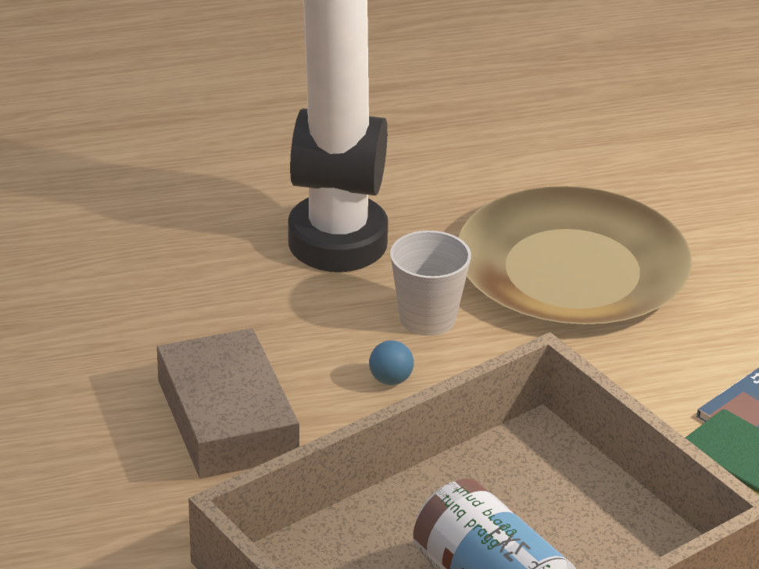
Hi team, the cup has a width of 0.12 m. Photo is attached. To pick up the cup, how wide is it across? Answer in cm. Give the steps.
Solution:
Physical span ~ 12.0 cm (given)
There's nothing to calculate: the width is 12.0 cm.
